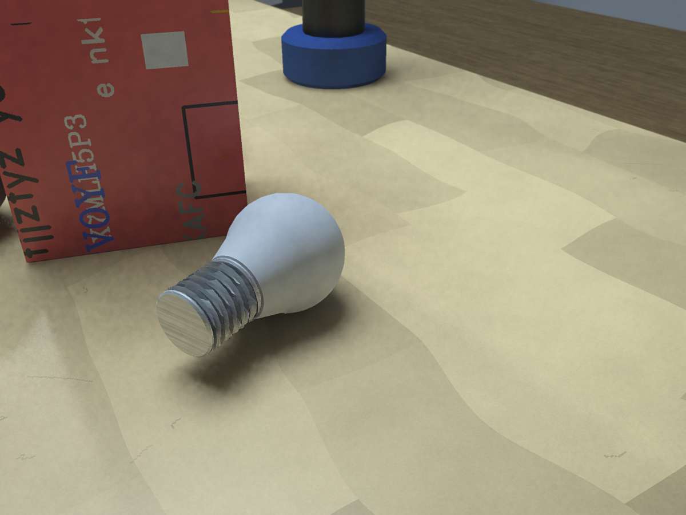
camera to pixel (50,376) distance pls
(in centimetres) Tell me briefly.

23.4 centimetres.

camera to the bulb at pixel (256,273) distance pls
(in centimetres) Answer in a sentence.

I'd estimate 22.9 centimetres.

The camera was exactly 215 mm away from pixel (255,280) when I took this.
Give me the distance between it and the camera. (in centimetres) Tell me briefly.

According to the information above, 21.5 centimetres.

